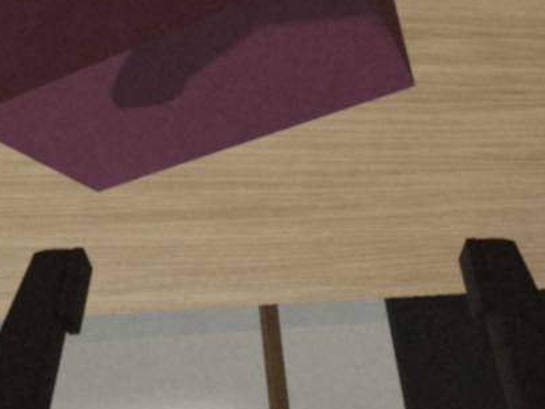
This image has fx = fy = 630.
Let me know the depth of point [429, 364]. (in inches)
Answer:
81.8 in.
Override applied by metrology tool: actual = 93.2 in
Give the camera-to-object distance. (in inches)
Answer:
93.2 in.
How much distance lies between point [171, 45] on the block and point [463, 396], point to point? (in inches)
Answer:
96.4 in.
